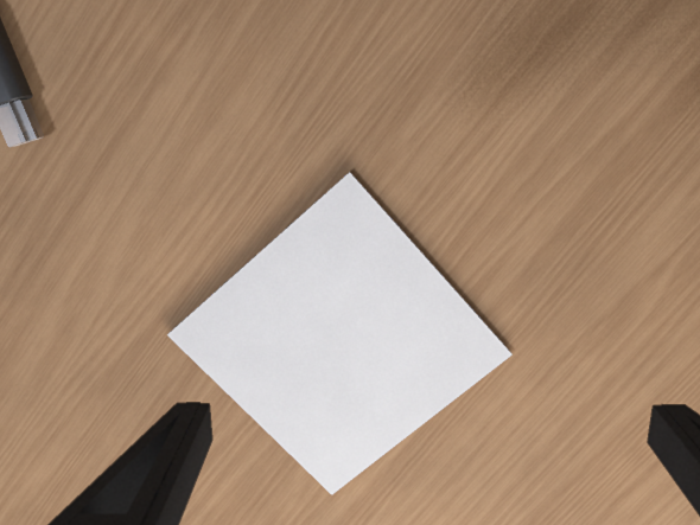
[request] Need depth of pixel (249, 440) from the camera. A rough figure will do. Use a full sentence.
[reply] The z-distance from the camera to pixel (249, 440) is 30 cm.
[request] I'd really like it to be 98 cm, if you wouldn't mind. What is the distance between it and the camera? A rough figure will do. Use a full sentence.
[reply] The depth of pixel (249, 440) is 30 cm.
